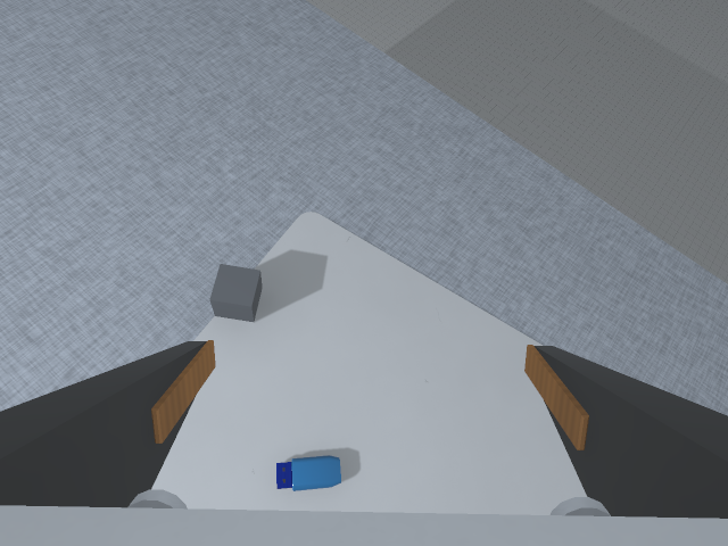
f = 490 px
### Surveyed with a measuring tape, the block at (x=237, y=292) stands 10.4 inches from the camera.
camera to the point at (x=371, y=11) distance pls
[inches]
56.2

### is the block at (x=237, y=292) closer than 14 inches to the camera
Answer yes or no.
Yes.

